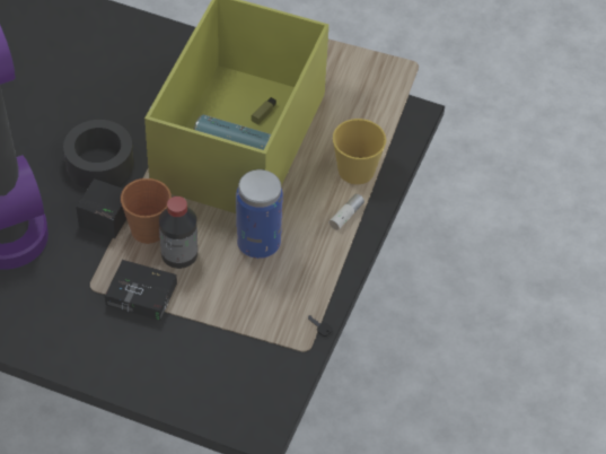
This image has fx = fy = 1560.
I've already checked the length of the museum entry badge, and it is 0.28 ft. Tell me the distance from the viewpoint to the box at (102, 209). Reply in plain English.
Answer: Around 8 ft.
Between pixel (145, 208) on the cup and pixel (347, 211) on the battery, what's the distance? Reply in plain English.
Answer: Just about 1 ft.
